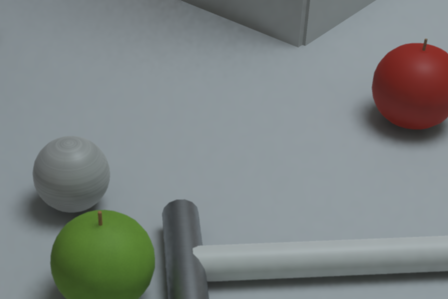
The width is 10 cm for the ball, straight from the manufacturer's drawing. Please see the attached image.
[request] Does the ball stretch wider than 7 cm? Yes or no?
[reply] yes
